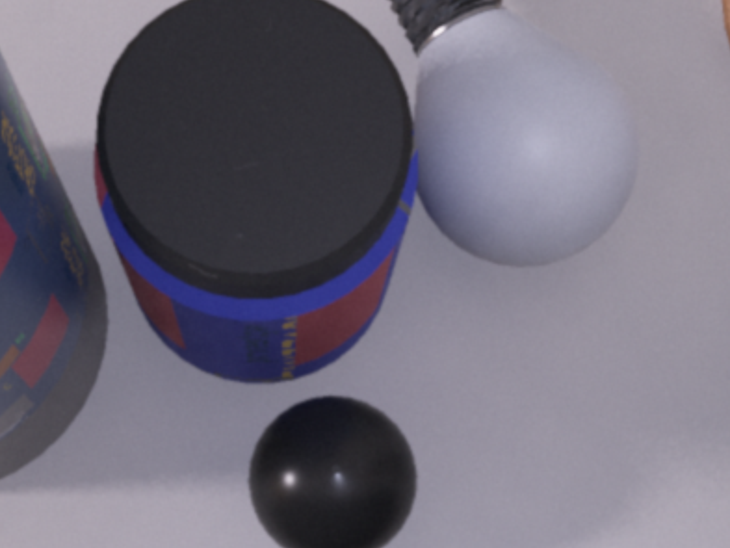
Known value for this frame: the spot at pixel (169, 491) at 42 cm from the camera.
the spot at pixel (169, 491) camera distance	42 cm
